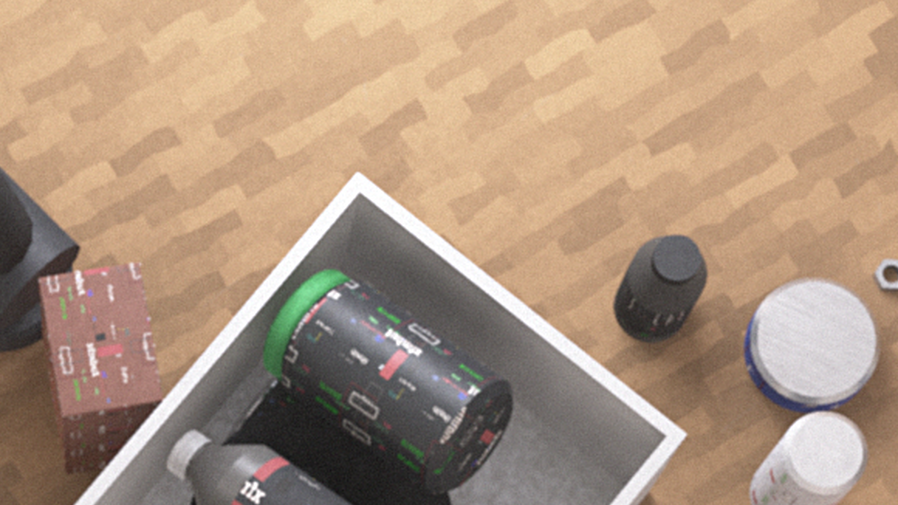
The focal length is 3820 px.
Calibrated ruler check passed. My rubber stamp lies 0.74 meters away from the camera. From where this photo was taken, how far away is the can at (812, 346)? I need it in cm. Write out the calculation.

Real span ≈ 9.0 cm
Edges: (763, 393), (860, 297)
Span in pixels = √((860 - 763)² + (393 - 297)²) = 136 px
Depth = focal length × real span / span in pixels = 3820 × 9.0 / 136 = 252.8 cm
